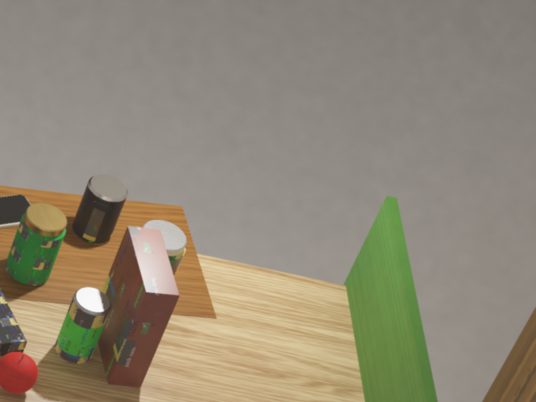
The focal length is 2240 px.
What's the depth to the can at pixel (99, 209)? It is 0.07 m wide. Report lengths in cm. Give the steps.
Physical size ≈ 7.0 cm (as stated)
Edge pixels: (81, 202), (119, 216)
Size in pixels = √((119 − 81)² + (216 − 202)²) = 40 px
Distance from the camera = focal length × physical size / size in pixels = 2240 × 7.0 / 40 = 392.0 cm
